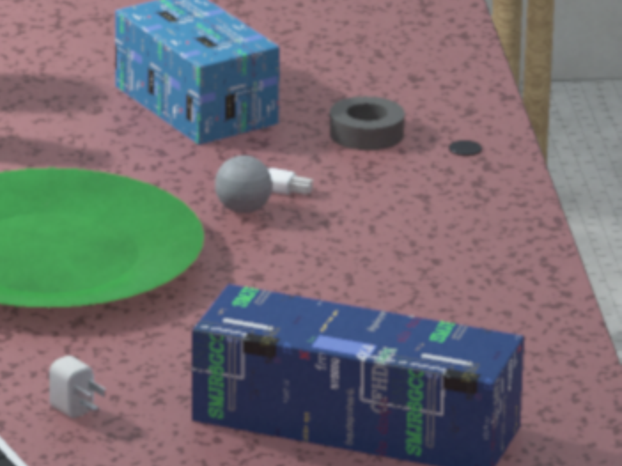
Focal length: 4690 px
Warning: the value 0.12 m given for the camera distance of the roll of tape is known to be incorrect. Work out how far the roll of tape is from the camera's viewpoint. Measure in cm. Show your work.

Real size ~ 5.5 cm
Opposite edges: (330, 123), (403, 123)
Apparent size = 403 - 330 = 73 px
Depth = focal length * real size / apparent size = 4690 * 5.5 / 73 = 353.4 cm
